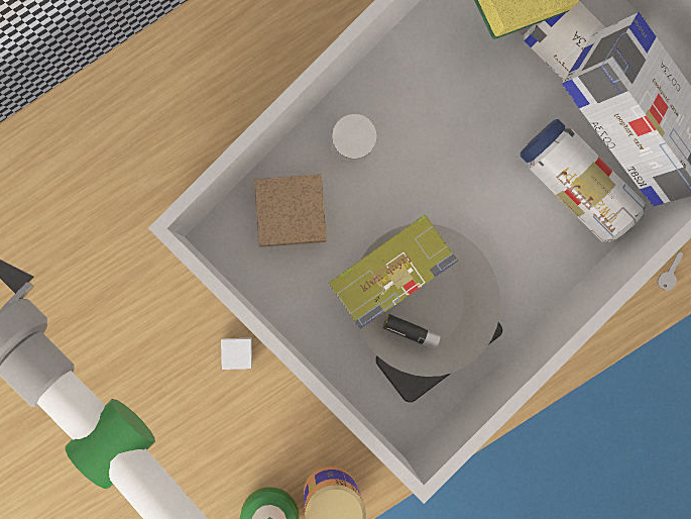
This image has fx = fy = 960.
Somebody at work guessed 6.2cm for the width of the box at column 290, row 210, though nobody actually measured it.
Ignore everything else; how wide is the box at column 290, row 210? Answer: 7.7cm
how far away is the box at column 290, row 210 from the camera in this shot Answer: 111.7cm
